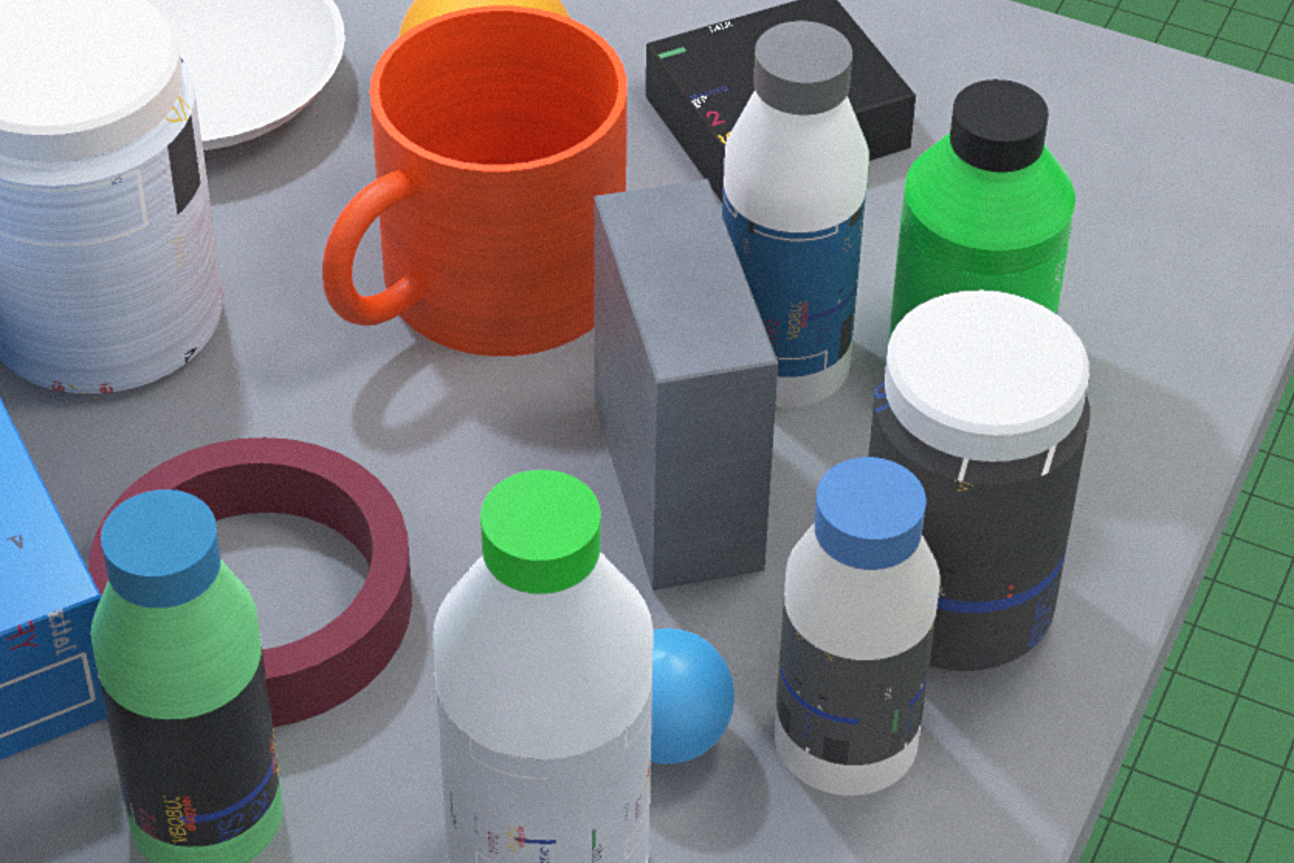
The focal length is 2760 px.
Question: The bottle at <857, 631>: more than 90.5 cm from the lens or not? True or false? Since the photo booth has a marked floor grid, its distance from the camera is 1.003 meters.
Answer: true

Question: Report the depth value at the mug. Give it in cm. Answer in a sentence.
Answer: That's 118.3 cm.

